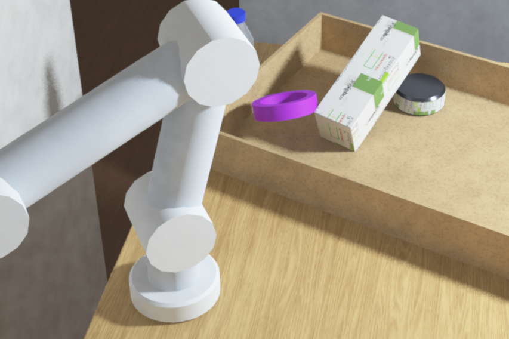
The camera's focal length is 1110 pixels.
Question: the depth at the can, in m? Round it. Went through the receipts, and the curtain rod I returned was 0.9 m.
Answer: 1.8 m

